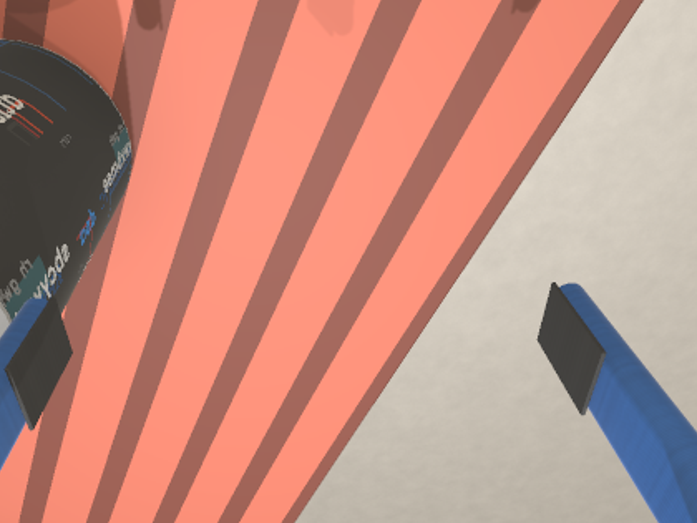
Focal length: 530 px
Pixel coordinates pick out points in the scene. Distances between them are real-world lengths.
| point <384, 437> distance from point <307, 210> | 166 centimetres |
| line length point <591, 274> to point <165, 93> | 147 centimetres |
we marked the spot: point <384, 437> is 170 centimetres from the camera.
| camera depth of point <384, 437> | 170 centimetres |
